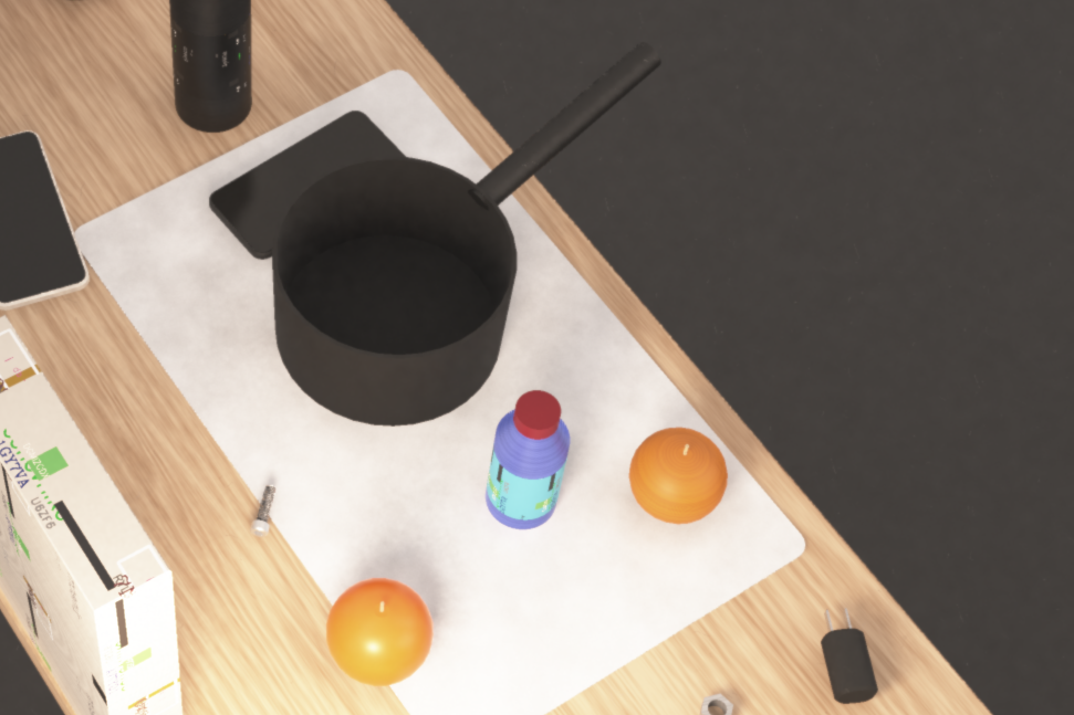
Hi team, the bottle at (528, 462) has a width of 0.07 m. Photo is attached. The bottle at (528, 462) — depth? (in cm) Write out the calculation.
Actual size = 7.0 cm (as stated)
Edges: (492, 452), (564, 466)
Size in pixels = √((564 − 492)² + (466 − 452)²) = 73 px
Focal length ≈ 2290 px
Depth = focal length × actual size ÷ size in pixels = 2290 × 7.0 ÷ 73 = 219.6 cm
